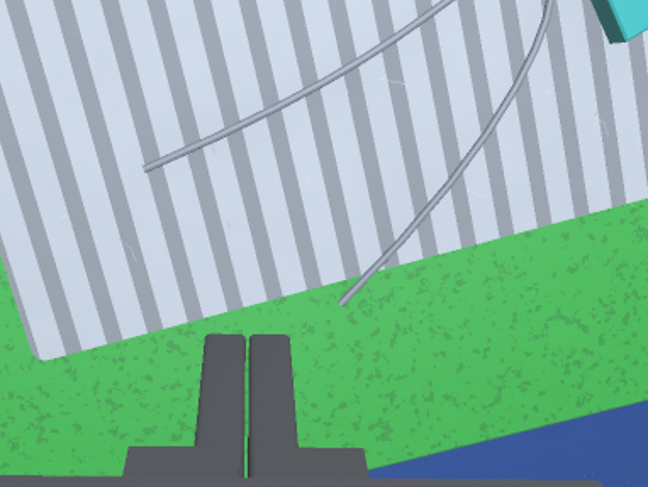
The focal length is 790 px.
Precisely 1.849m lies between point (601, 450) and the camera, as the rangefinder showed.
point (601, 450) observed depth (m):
1.849
